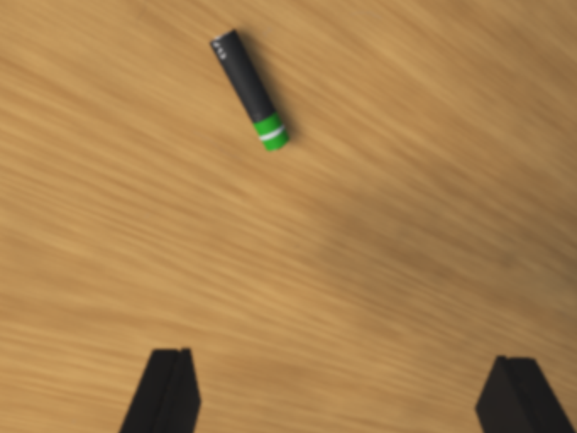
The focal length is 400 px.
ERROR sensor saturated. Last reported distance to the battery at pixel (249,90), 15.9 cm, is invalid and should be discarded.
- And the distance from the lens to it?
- about 14.3 cm
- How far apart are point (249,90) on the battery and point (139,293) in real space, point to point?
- about 10.9 cm
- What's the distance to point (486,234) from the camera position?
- about 19.6 cm
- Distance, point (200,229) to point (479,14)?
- about 14.2 cm
